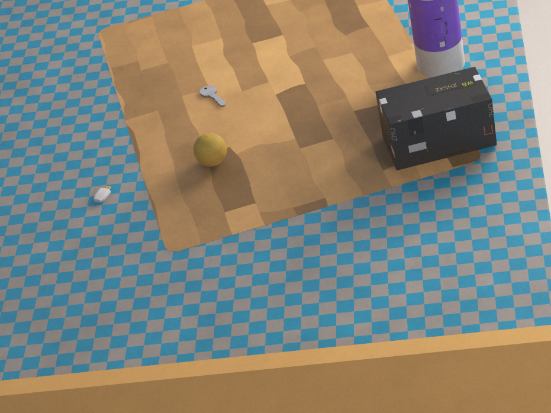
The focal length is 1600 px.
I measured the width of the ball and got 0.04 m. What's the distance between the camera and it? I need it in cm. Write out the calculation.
Real size ≈ 4.0 cm, as given
Edge pixels: (193, 149), (226, 149)
Apparent size = 226 - 193 = 33 px
Distance from the camera = focal length × real size / apparent size = 1600 × 4.0 / 33 = 193.9 cm
